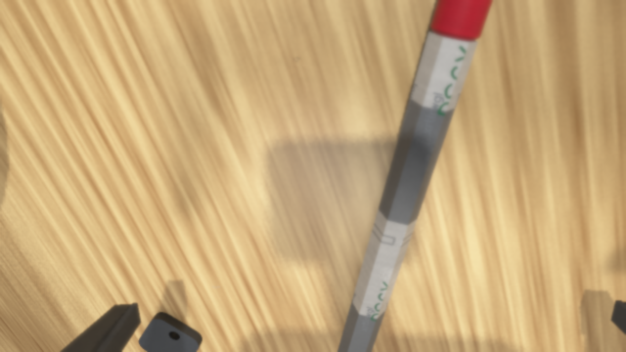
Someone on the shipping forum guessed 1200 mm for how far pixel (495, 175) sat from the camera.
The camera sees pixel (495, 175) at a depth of 98 mm.
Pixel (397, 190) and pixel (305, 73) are 34 mm apart.
